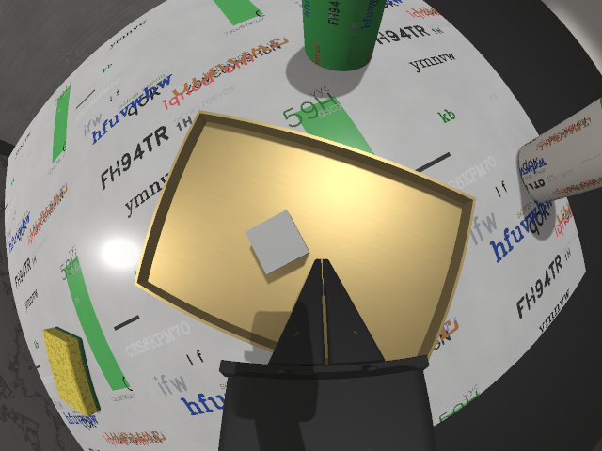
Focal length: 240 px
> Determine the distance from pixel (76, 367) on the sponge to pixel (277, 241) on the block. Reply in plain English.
27.9 cm
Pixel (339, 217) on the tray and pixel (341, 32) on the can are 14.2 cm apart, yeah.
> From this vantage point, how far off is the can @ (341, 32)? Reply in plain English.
13.7 cm.
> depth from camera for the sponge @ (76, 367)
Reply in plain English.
Depth: 15 cm.
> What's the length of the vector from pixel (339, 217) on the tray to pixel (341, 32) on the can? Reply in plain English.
It comes to 14.2 cm.
